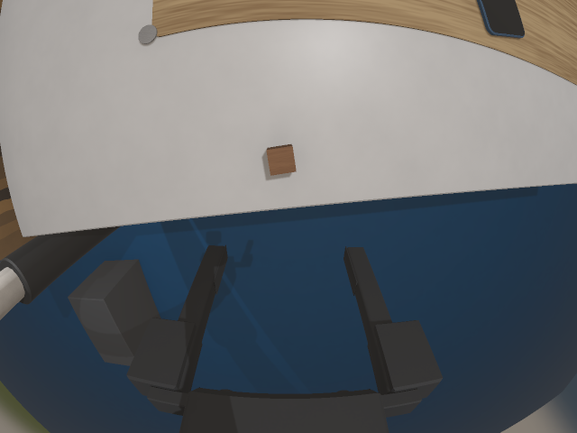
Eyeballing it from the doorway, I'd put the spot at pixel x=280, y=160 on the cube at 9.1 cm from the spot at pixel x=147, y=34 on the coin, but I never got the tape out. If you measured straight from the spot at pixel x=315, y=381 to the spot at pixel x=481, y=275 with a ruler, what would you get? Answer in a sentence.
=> The straight-line distance between the spot at pixel x=315, y=381 and the spot at pixel x=481, y=275 is 105.6 cm.
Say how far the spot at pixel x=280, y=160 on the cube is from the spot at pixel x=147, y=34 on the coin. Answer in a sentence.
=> Measured in 3D, the distance from the spot at pixel x=280, y=160 on the cube to the spot at pixel x=147, y=34 on the coin is 18.8 cm.
